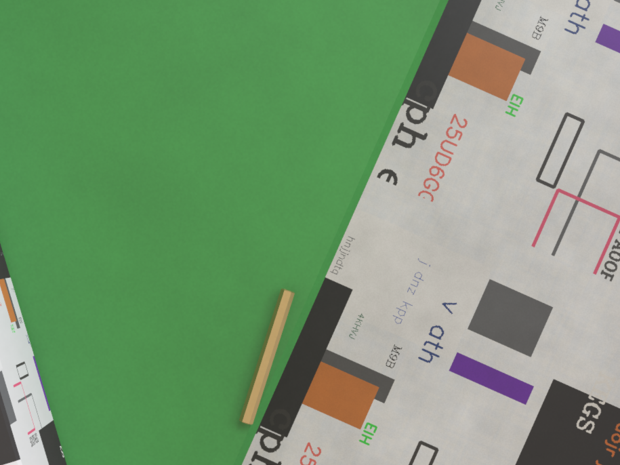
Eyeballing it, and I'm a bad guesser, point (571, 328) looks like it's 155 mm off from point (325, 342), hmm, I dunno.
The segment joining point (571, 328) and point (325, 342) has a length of 159 mm.
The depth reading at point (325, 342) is 1187 mm.
